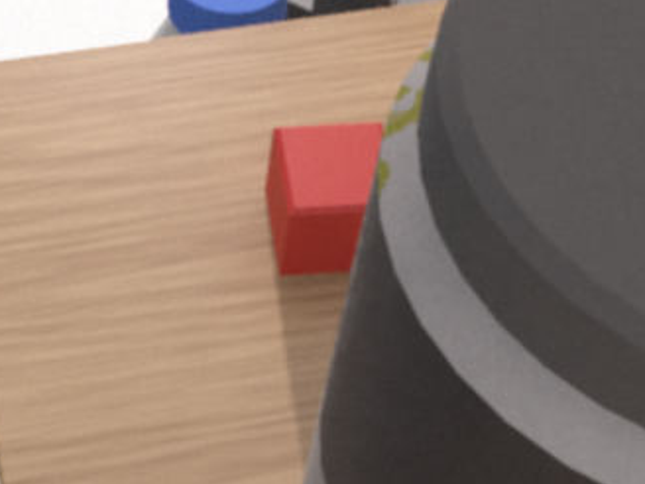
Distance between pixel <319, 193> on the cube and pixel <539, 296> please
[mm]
Roughly 155 millimeters.
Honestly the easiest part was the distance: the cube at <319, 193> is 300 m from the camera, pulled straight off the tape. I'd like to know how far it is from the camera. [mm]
That 300 m doesn't fit this picture. I'd estimate 300 millimeters.
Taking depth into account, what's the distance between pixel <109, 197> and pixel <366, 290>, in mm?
Roughly 151 millimeters.
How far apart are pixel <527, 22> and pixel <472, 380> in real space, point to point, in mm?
Roughly 37 millimeters.
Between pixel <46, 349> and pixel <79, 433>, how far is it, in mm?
Roughly 20 millimeters.
